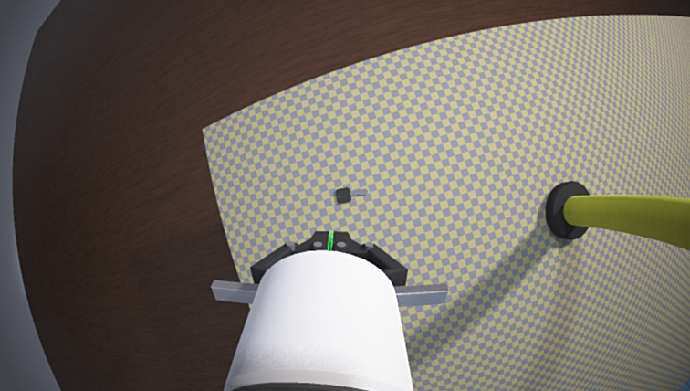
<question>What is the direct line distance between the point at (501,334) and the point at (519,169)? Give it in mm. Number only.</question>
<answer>255</answer>
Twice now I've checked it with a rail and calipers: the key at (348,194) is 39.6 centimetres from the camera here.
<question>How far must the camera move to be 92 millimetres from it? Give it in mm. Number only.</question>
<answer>304</answer>
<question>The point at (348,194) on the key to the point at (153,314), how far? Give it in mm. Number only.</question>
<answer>1699</answer>
